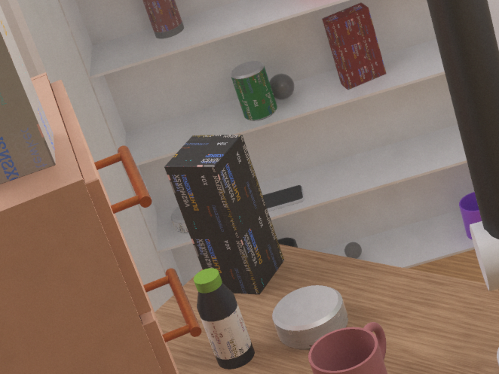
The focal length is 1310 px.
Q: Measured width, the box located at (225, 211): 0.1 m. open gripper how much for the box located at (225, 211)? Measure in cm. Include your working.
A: Real span ≈ 10.0 cm (as stated)
There's nothing to calculate: the width is 10.0 cm.
